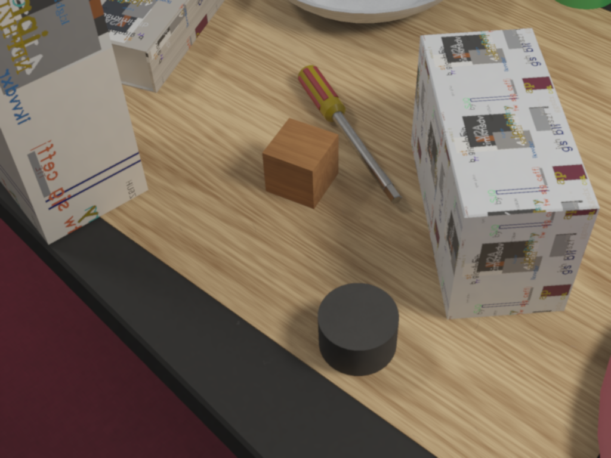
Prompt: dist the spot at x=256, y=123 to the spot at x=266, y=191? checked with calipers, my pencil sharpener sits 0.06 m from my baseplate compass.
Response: 0.058 m.

